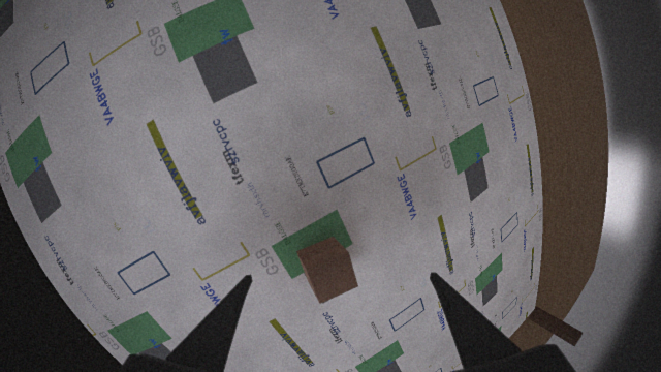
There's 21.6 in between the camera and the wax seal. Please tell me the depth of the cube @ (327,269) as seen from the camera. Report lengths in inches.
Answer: 6.5
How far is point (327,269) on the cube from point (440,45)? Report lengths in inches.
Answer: 8.1
